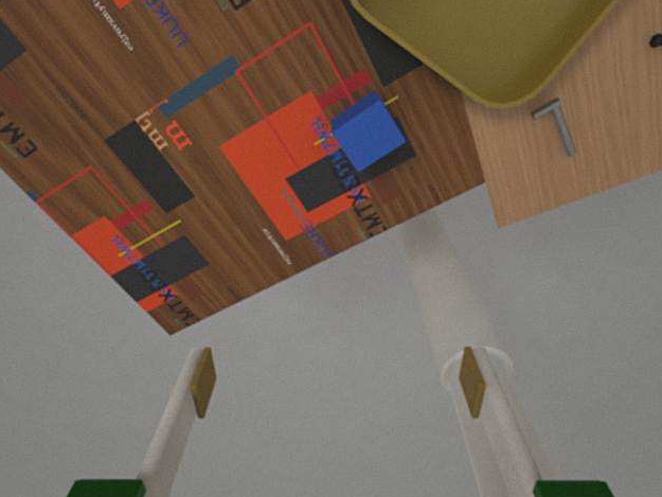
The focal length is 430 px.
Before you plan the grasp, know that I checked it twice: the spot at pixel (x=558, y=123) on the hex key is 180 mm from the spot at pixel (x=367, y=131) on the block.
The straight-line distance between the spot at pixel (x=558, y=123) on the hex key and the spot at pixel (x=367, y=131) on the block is 180 mm.
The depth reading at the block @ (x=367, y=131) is 358 mm.
